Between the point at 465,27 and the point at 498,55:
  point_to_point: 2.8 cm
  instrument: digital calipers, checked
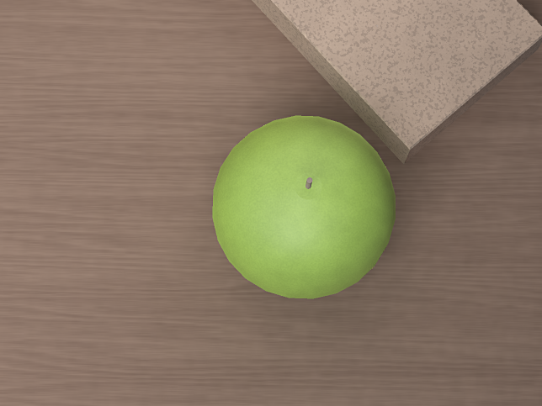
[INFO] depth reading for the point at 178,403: 99 cm
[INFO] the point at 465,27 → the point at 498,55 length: 2.8 cm
